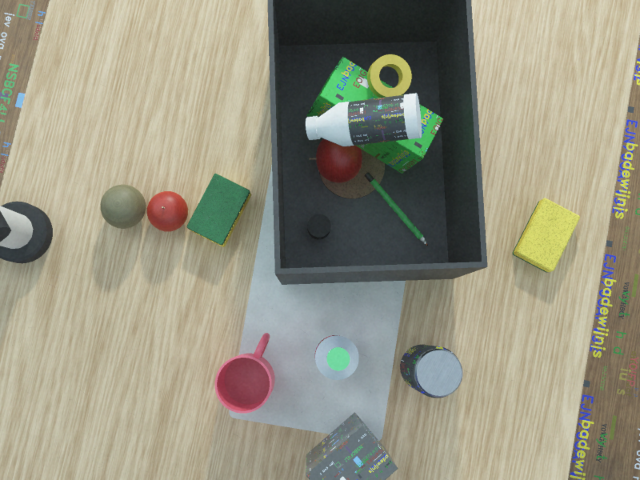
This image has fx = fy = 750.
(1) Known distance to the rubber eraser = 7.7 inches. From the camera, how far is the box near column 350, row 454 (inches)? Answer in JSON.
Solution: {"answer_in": 37.4}
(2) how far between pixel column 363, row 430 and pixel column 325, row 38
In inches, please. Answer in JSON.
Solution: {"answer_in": 23.1}
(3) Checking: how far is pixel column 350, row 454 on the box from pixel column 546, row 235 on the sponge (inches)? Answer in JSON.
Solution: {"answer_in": 17.4}
